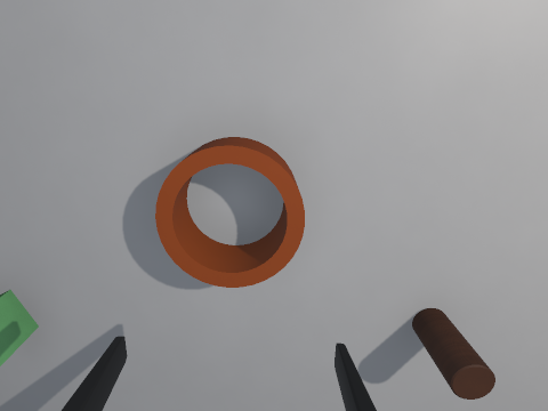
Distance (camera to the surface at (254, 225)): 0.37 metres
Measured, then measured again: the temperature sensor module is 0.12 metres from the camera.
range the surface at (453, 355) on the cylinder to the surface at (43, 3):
0.474 metres.
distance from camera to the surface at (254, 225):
0.37 metres.
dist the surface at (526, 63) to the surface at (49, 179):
0.451 metres.
